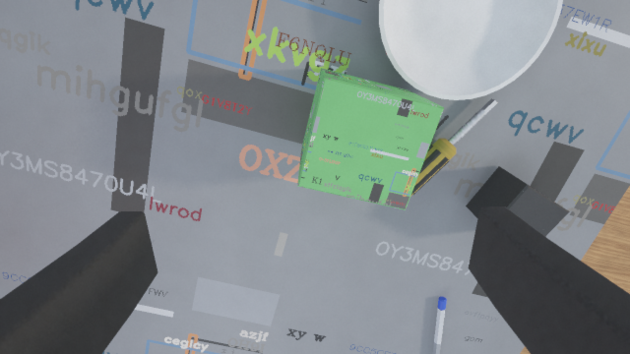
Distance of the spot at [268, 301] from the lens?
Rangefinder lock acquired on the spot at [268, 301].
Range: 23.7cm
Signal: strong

23.7cm.

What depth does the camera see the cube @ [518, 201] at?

17.7cm.

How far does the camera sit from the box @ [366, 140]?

14cm.

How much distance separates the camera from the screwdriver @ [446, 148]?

18.5cm.

